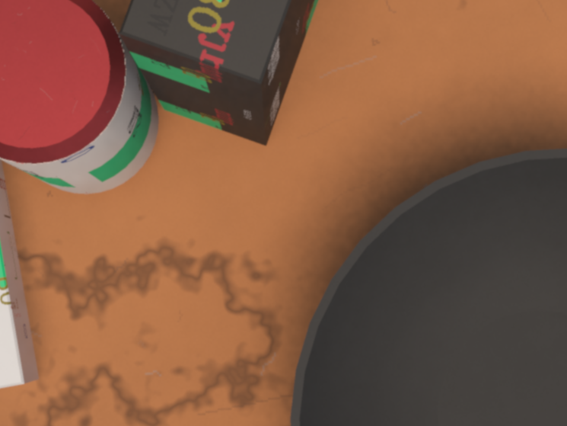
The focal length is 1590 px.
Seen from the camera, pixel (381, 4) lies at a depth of 59 cm.
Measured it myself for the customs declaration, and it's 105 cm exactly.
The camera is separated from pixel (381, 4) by 105 cm.
